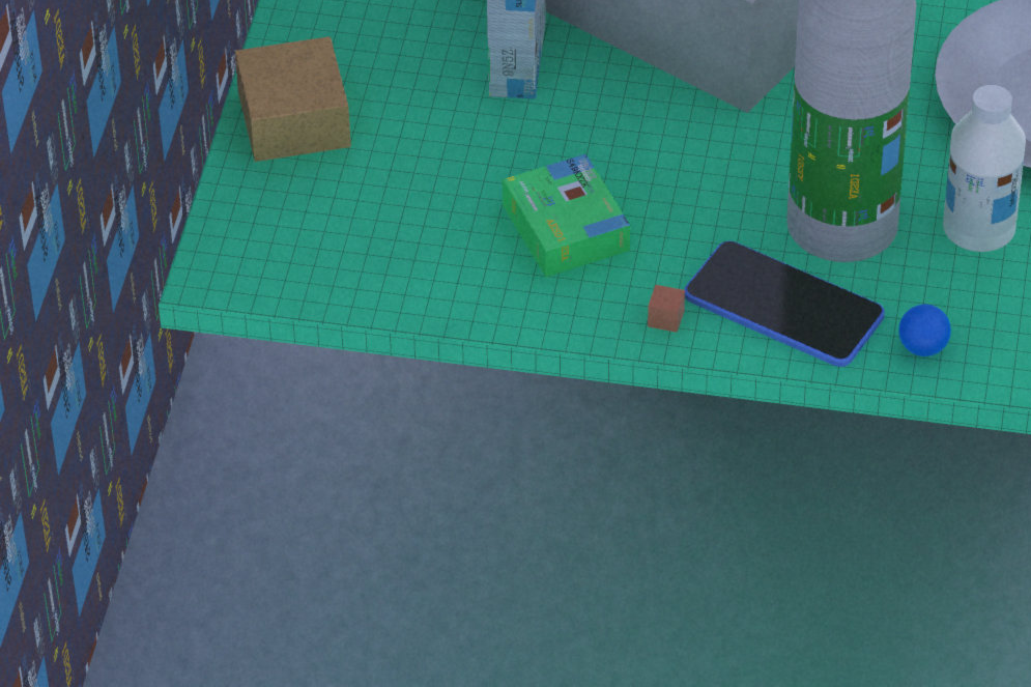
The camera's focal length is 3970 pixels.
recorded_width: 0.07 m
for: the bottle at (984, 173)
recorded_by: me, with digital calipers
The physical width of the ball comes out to 0.05 m.
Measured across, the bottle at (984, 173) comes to 0.07 m.
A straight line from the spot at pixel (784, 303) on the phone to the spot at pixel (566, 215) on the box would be 0.23 m long.
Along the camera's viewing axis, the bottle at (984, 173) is 3.73 m out.
